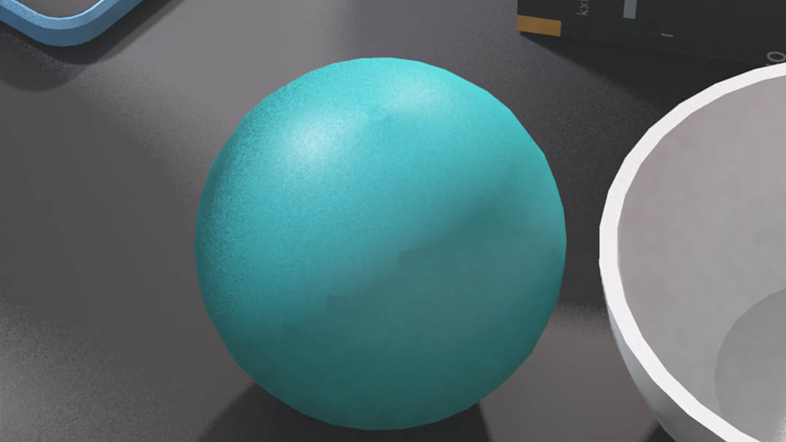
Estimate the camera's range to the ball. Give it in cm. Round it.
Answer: 35 centimetres
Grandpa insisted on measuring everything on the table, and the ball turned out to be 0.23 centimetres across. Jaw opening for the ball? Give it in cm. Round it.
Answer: About 6 centimetres, going by the photo. Is 0.23 centimetres a typo?
